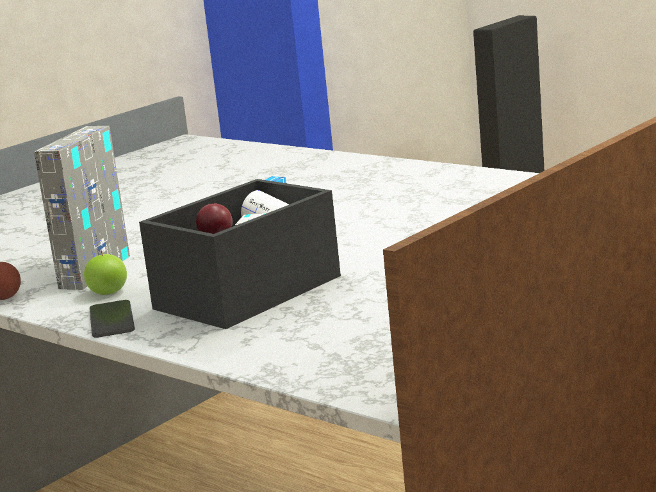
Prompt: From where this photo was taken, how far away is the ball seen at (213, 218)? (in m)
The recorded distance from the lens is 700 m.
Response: Roughly 2.3 m. The 700 m figure must have the wrong number or unit.

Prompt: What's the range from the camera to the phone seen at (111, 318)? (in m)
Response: 2.3 m

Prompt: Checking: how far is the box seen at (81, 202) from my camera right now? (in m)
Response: 2.5 m

